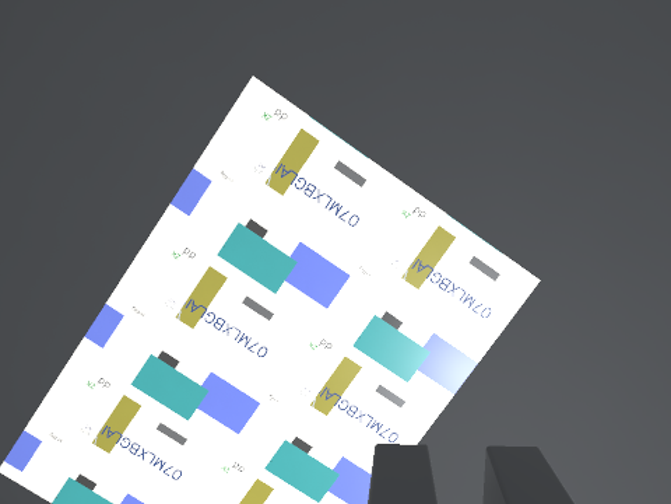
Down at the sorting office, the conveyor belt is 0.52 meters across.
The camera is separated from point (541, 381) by 0.364 meters.
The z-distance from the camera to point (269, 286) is 0.363 meters.
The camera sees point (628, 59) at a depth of 0.333 meters.
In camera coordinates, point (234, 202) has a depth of 0.357 meters.
